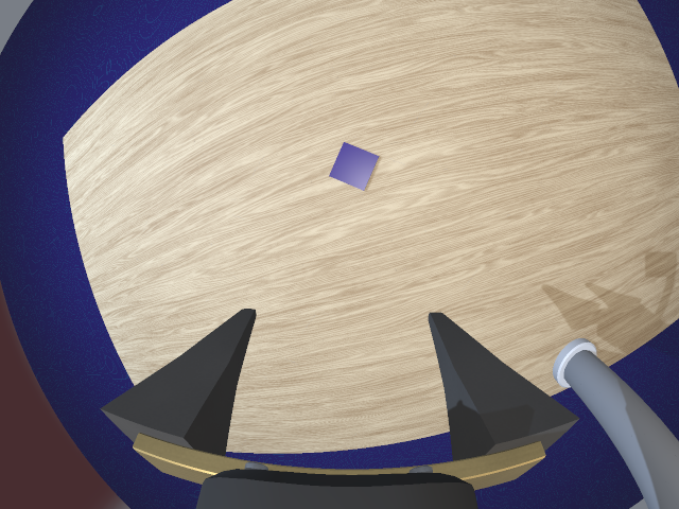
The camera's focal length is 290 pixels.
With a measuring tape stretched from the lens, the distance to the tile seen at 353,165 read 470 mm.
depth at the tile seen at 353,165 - 470 mm
